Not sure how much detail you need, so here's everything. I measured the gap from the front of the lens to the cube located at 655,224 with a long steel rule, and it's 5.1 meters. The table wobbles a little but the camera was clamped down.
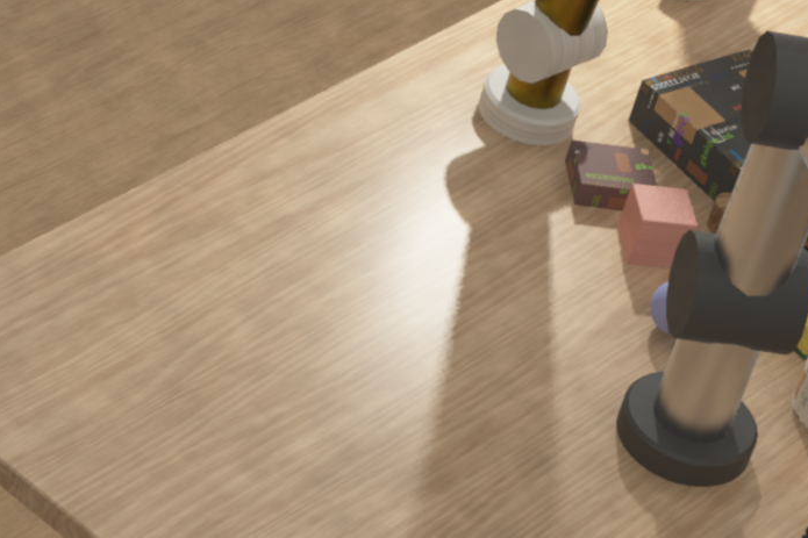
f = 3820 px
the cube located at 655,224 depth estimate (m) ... 5.1
